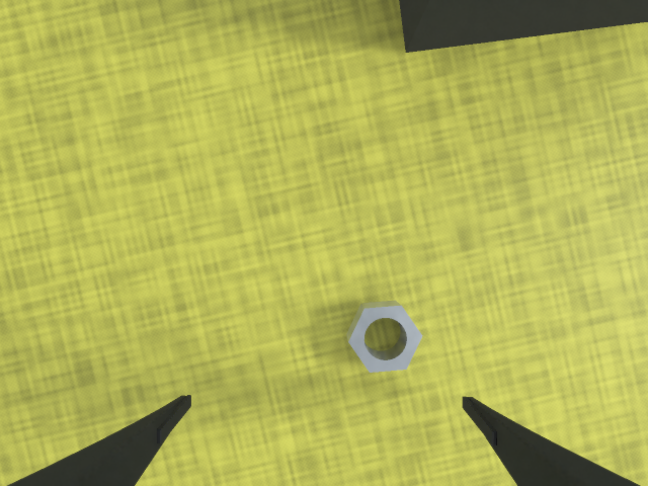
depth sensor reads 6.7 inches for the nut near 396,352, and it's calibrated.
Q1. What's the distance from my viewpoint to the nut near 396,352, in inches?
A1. 6.7 inches.

